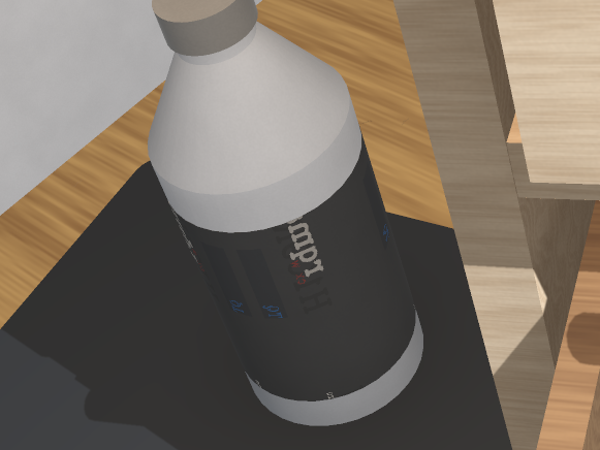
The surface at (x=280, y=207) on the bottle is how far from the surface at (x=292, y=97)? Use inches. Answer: 1.4 inches
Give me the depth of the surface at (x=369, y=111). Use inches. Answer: 25.8 inches
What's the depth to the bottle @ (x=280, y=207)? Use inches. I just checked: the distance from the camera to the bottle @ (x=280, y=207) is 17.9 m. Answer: About 17.9 inches, going by the photo. Is 17.9 m a typo?
